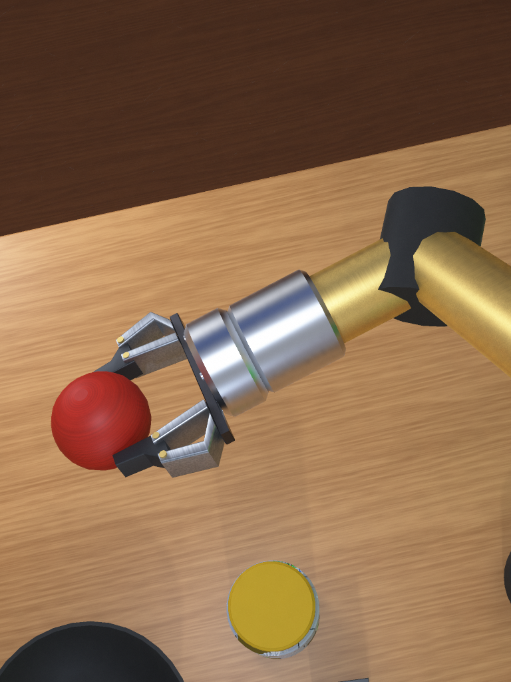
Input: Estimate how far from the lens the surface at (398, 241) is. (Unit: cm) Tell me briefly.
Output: 62.4 cm from the camera.
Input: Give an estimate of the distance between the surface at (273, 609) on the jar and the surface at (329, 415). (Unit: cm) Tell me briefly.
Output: Around 19.3 cm, point to point.
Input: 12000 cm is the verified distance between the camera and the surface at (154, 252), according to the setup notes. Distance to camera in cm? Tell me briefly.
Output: I think there's been a mix-up: it looks like 92.7 cm, not 12000 cm.
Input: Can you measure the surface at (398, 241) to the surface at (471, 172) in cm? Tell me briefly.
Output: Roughly 33.9 cm in a straight line.
